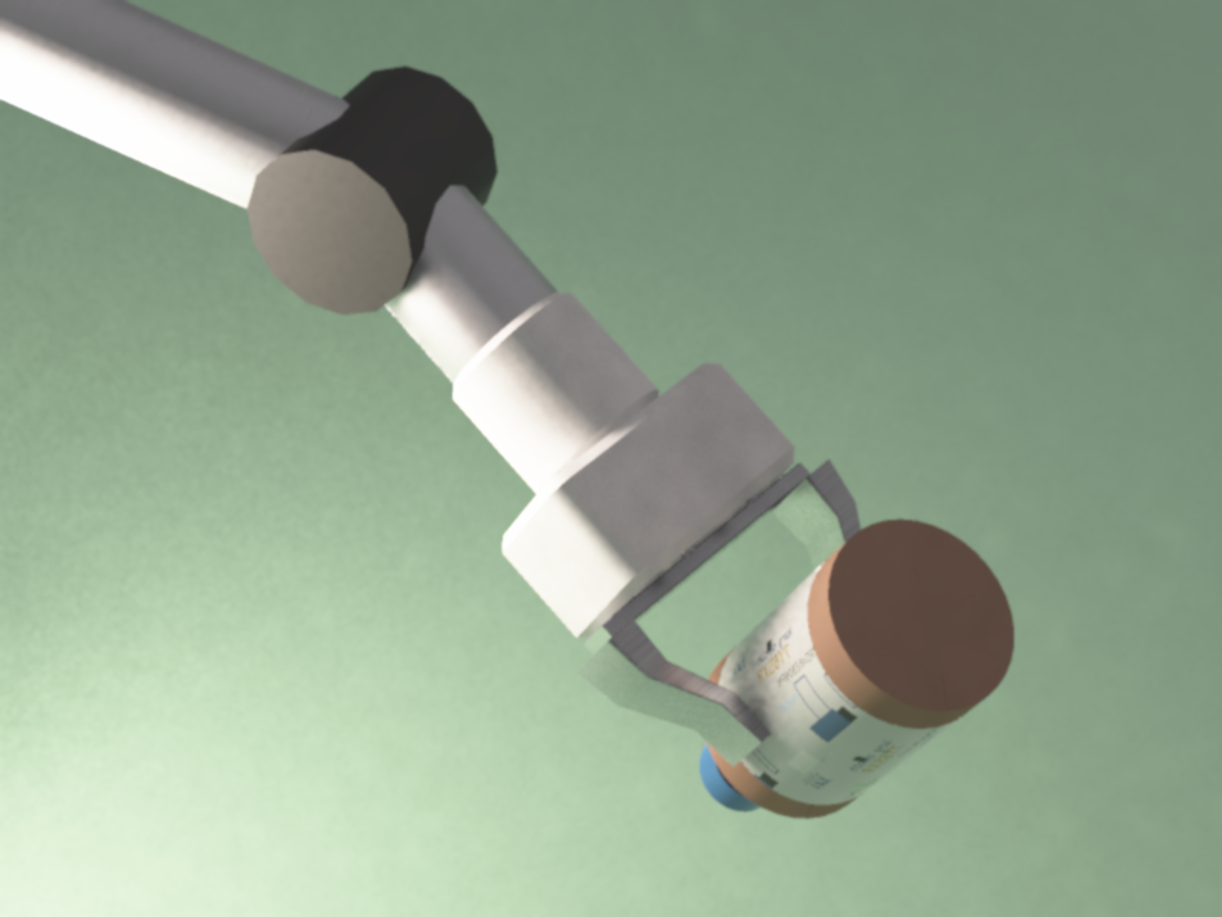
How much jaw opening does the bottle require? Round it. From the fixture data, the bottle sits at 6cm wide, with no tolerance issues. 6cm
